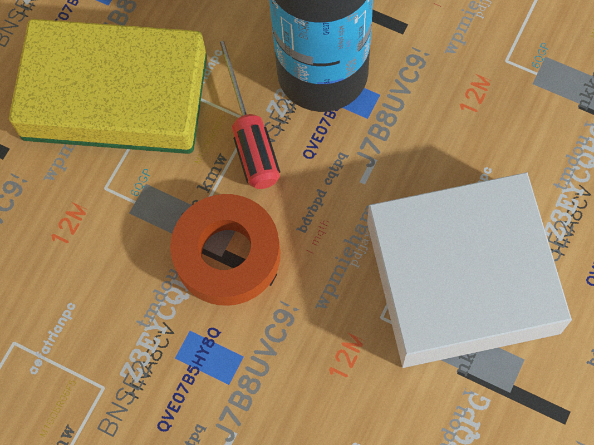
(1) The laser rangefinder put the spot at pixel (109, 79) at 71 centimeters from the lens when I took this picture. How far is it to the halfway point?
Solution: 35.5 centimeters
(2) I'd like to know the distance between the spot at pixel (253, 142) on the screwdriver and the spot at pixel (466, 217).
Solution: 14.1 centimeters
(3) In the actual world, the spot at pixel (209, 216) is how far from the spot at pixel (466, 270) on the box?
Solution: 15.9 centimeters
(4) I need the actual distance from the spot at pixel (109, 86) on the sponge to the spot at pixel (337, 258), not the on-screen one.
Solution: 17.8 centimeters
